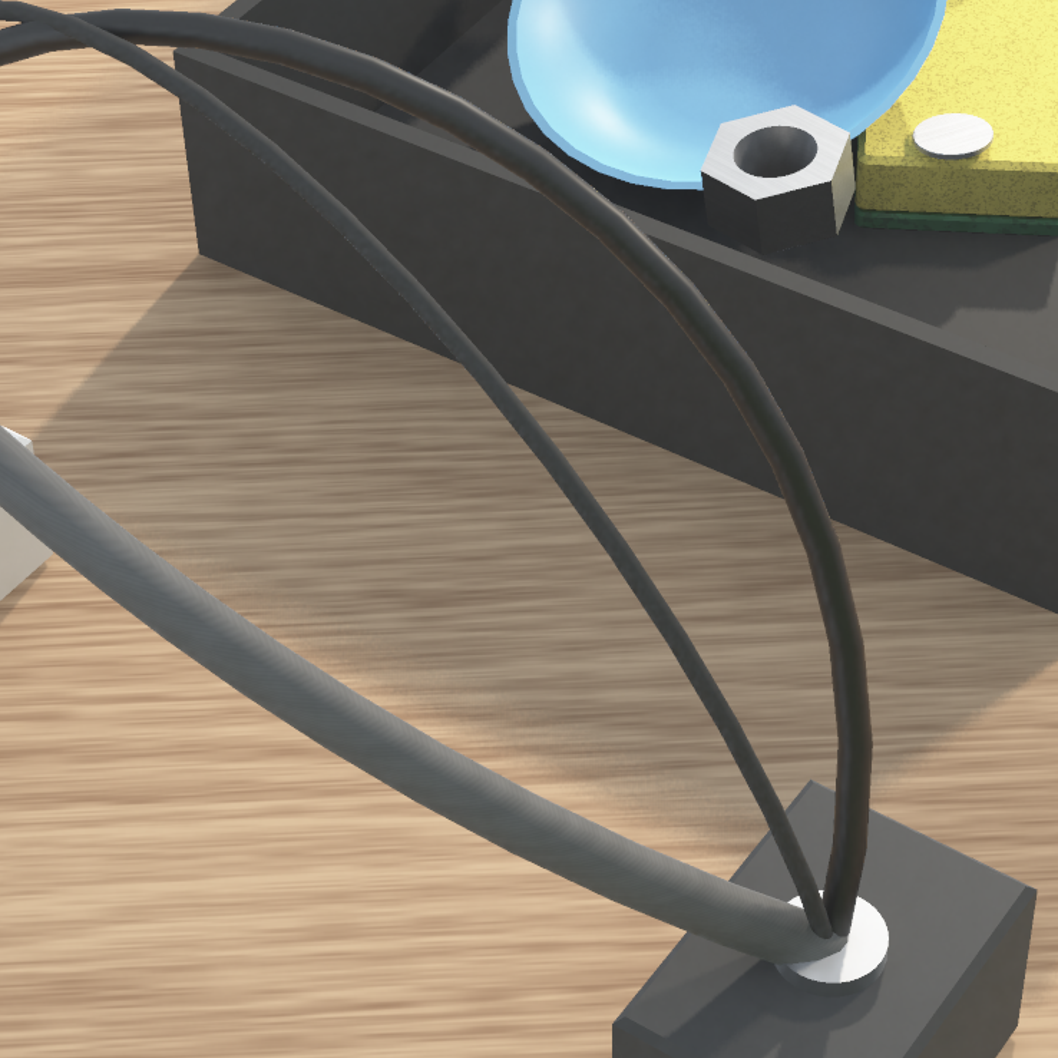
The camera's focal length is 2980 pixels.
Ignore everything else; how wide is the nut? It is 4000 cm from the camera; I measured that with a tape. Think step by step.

4000 cm can't be right, so I'll go by the picture.
Distance from the camera ≈ 85.0 cm
Edge pixels: (705, 198), (852, 161)
Size in the image = √((852 - 705)² + (198 - 161)²) = 152 px
Actual size = distance from the camera · size in the image / focal length = 85.0 · 152 / 2980 = 4.3 cm
